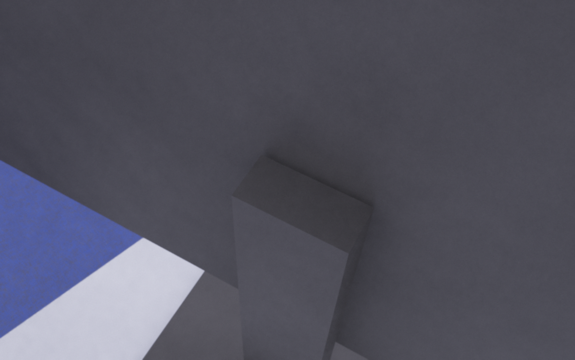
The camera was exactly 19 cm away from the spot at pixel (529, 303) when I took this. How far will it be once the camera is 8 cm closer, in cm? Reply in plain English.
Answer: That comes to 11 cm.
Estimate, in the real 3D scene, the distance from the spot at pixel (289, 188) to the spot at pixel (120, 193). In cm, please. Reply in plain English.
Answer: 13 cm
